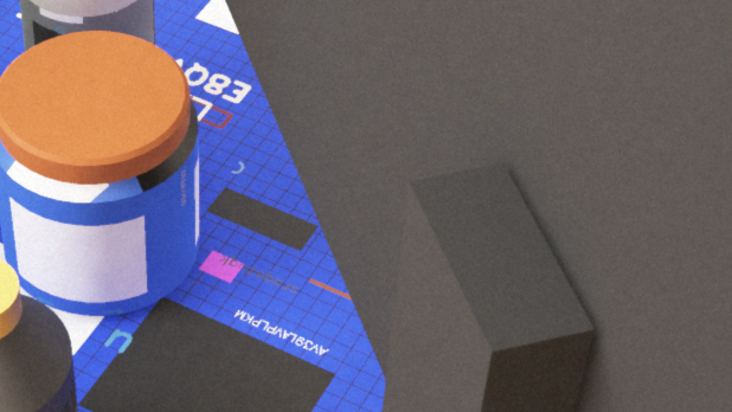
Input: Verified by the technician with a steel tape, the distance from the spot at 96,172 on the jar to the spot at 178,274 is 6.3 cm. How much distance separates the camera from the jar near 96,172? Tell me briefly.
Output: That's 49.4 cm.
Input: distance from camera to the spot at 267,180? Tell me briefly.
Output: The depth is 59 cm.
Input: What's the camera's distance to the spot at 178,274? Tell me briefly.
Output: It's 54.5 cm away.
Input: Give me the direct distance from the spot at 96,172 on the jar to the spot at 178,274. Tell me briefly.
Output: I get 6.3 cm.
